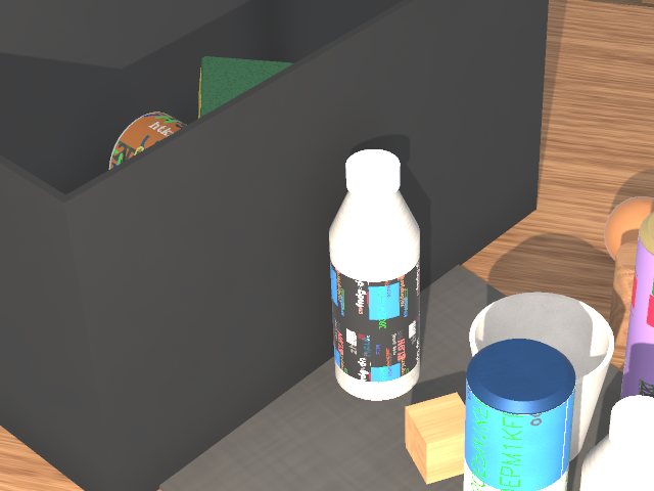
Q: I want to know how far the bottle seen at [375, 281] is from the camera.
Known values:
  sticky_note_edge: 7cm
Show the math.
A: Actual size ≈ 5.0 cm
Opposite edges: (331, 275), (419, 275)
Size in the image = 419 - 331 = 88 px
Focal length ≈ 1550 px
Depth = focal length * actual size / size in the image = 1550 * 5.0 / 88 = 88.1 cm
